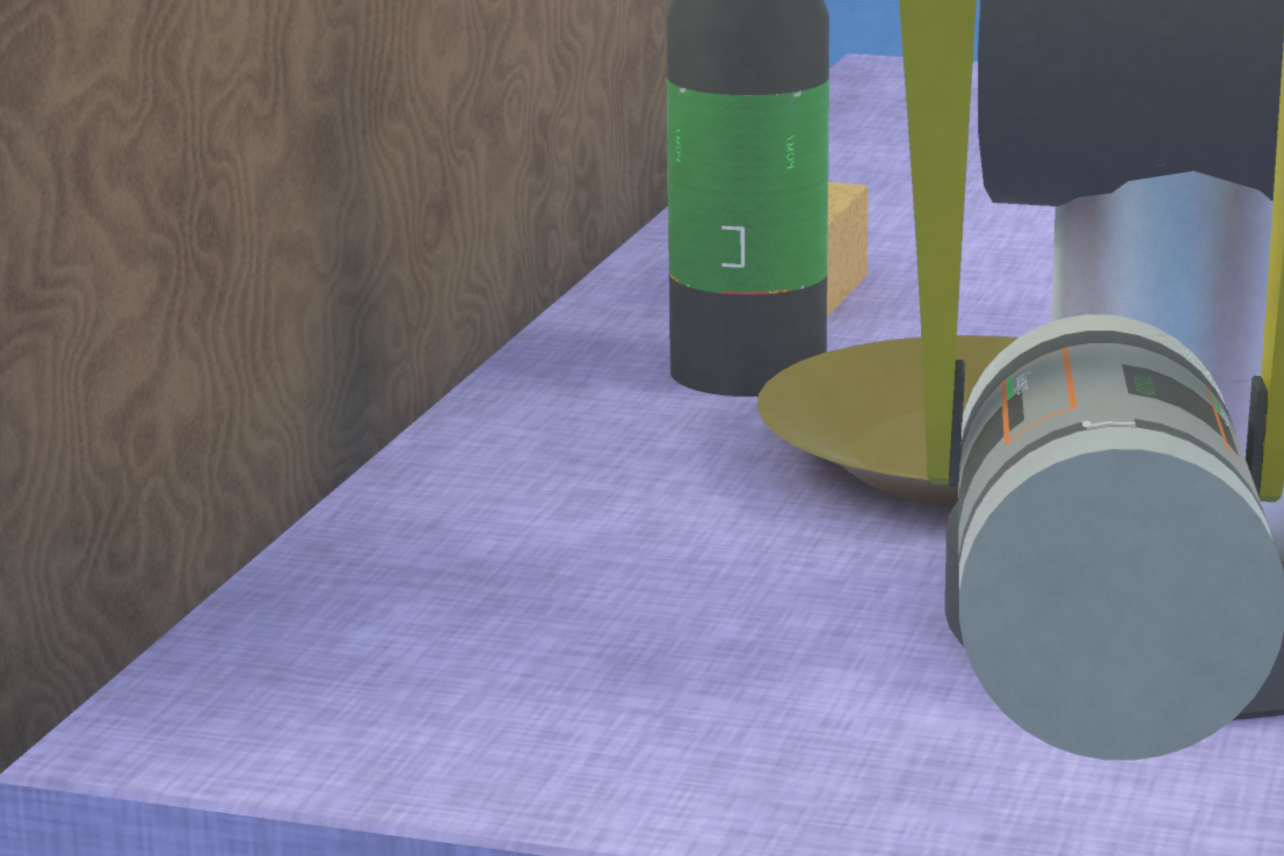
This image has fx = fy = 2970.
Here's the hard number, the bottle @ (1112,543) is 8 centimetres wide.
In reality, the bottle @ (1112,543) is 8 centimetres wide.
